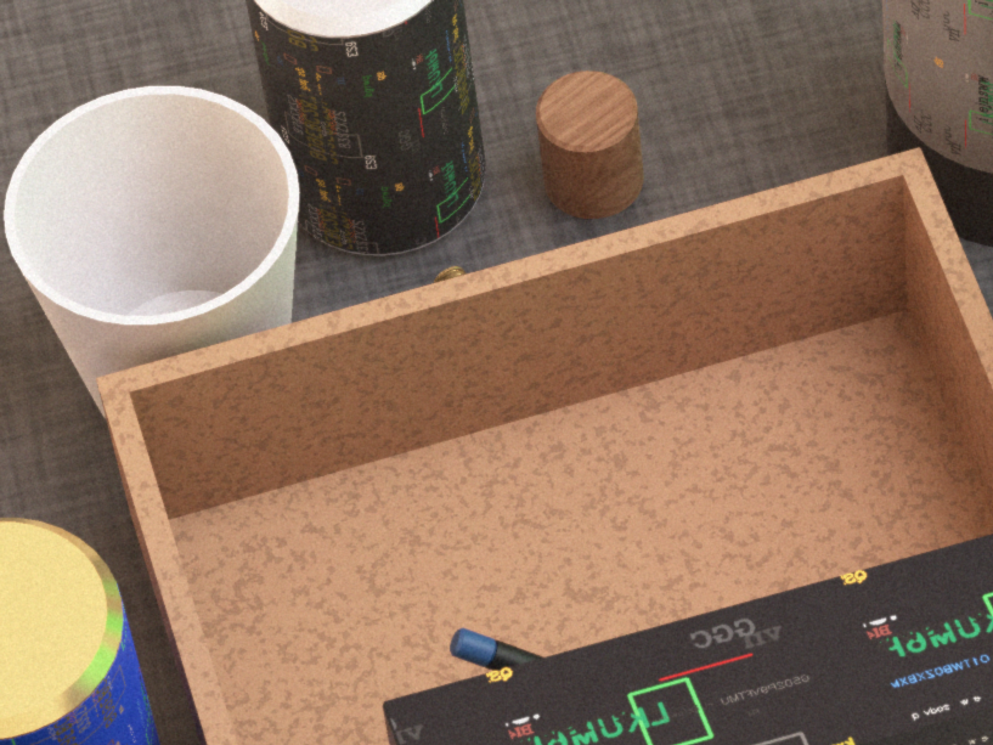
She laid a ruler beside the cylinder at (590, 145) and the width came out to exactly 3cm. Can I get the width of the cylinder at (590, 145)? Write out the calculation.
Physical size = 3.0 cm (from the question)
Answer: 3.0 cm
